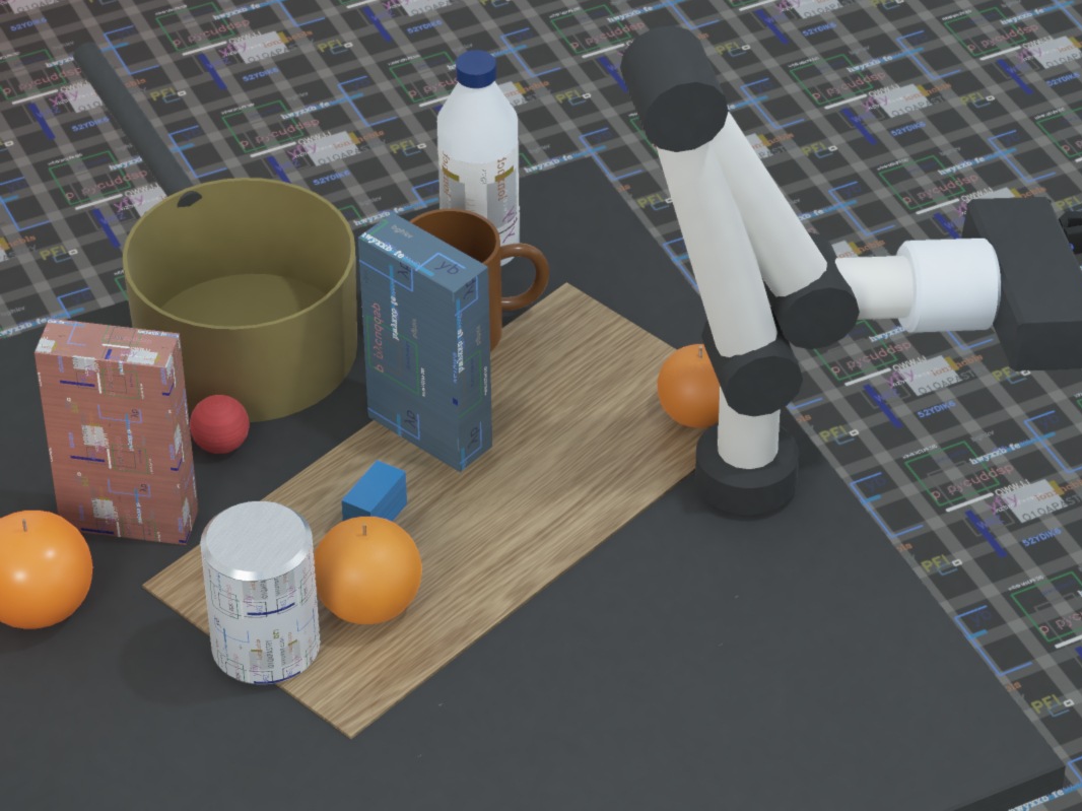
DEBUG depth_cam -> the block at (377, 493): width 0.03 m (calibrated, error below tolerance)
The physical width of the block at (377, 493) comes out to 0.03 m.
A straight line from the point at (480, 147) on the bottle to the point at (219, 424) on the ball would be 0.21 m long.
